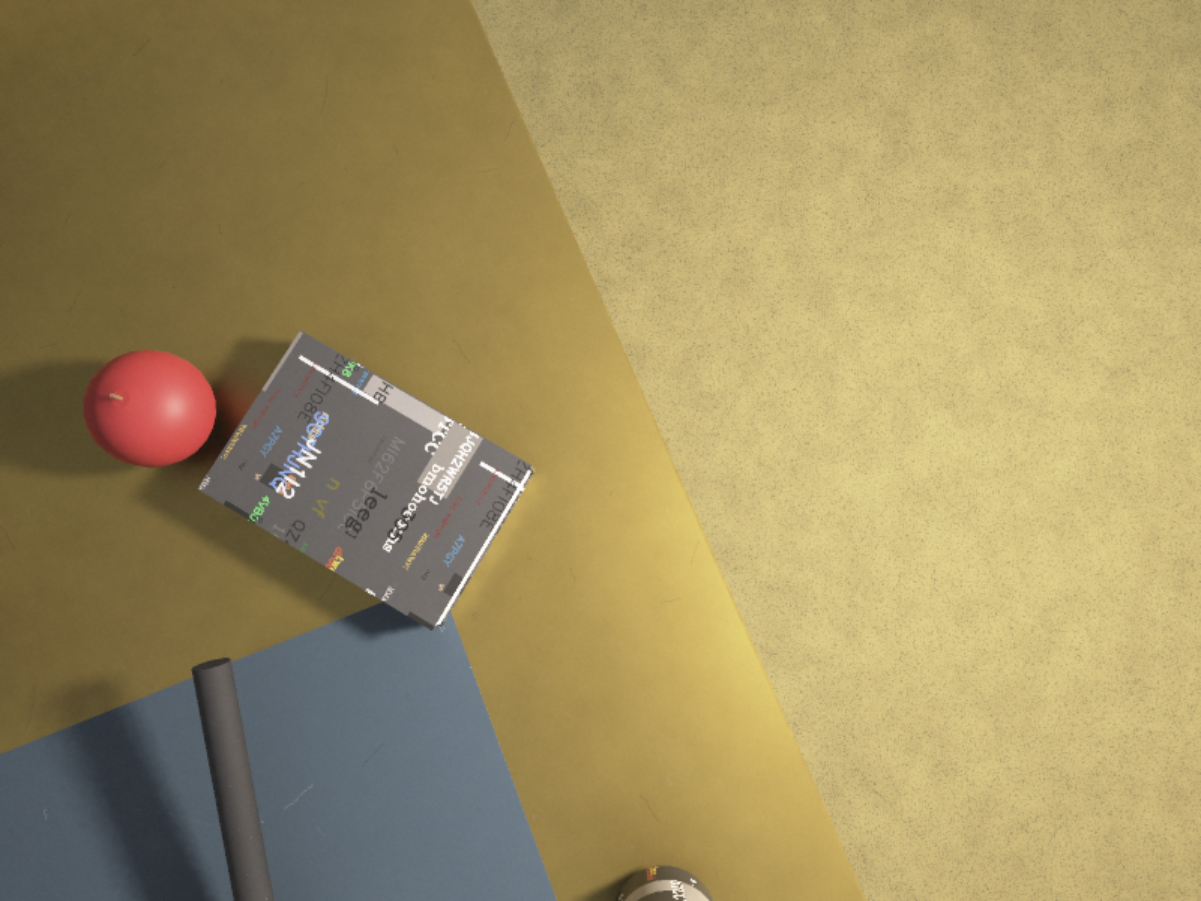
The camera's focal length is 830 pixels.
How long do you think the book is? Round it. Roughly 19cm at its longest.
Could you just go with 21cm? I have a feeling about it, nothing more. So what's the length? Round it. It comes to about 19cm.
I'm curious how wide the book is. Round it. I'd say 12cm.
